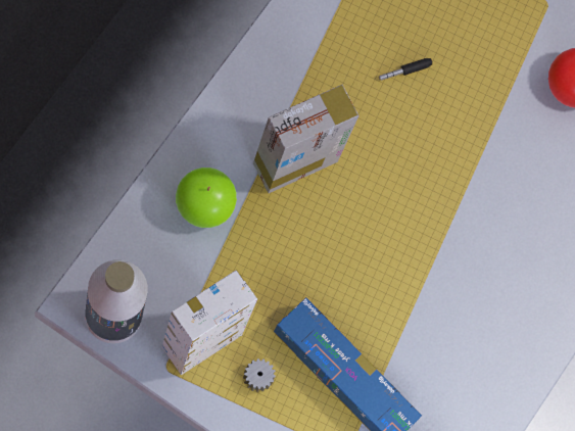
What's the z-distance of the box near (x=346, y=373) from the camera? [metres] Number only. 2.44
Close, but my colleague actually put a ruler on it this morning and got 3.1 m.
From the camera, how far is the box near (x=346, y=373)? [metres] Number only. 3.1
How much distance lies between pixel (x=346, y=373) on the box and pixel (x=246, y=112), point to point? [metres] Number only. 0.42
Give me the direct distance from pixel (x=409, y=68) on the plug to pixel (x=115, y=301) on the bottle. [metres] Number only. 0.62
